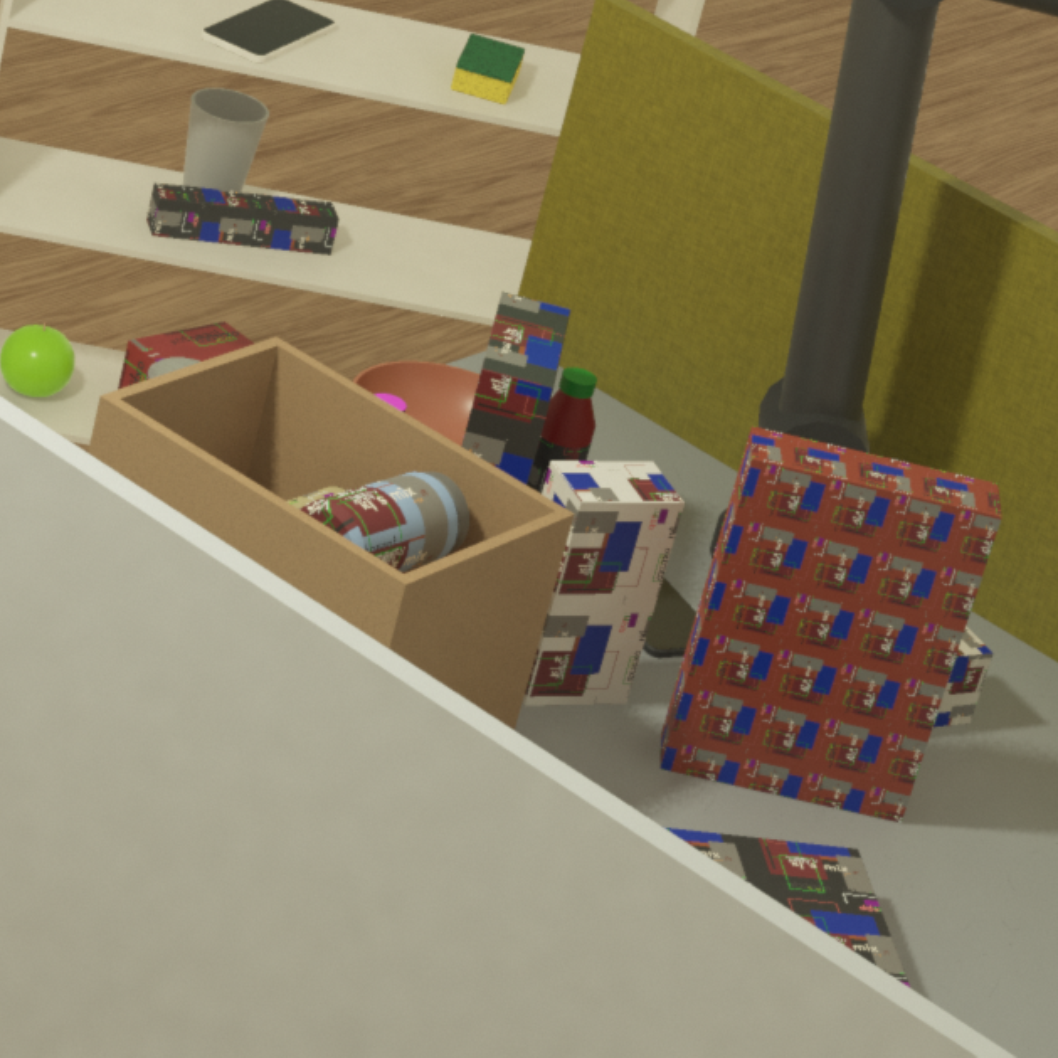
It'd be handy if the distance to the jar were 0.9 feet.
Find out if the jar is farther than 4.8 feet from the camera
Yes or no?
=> yes
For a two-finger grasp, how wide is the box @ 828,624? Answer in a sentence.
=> The true width of the box @ 828,624 is 0.7 feet.
